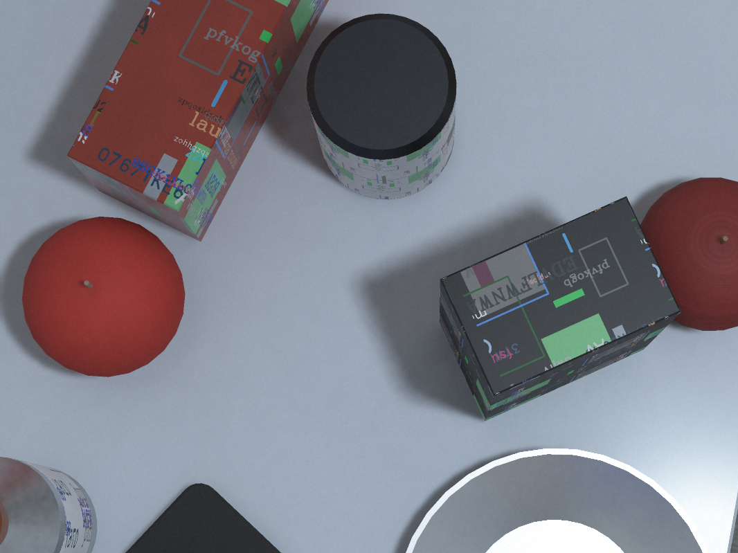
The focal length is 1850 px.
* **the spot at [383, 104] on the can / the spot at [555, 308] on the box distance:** 14 centimeters.
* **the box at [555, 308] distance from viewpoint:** 84 centimeters.
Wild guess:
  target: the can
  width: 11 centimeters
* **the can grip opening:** 7 centimeters.
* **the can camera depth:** 90 centimeters.
